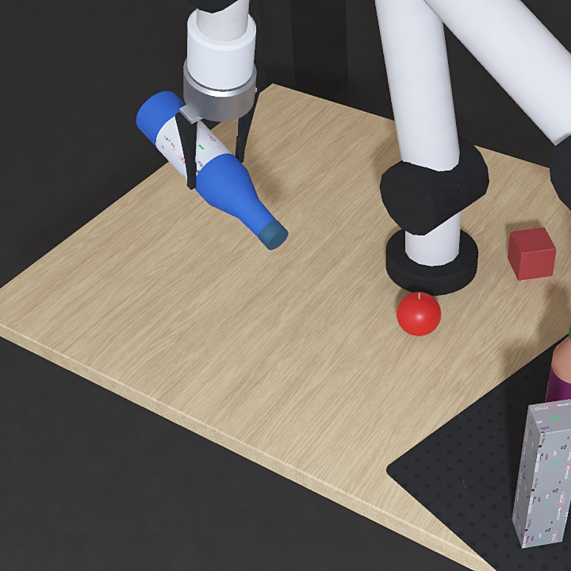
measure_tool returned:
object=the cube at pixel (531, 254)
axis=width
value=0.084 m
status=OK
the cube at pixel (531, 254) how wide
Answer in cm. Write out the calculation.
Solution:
True span ≈ 8.4 cm (as stated)
There's nothing to calculate: the width is 8.4 cm.
